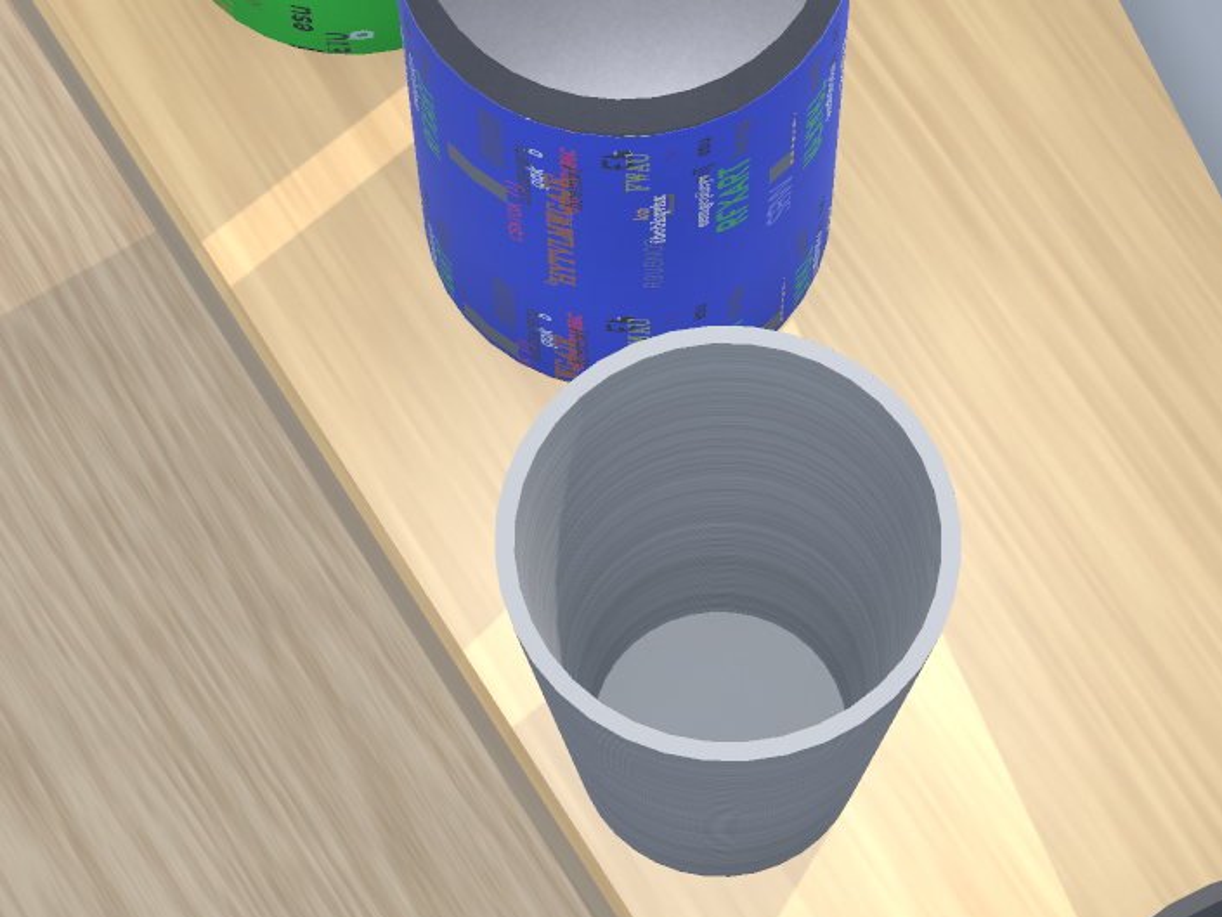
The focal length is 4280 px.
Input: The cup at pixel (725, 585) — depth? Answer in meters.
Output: 0.739 m.
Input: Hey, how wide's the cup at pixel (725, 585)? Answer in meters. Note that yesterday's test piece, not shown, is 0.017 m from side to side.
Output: 0.07 m.
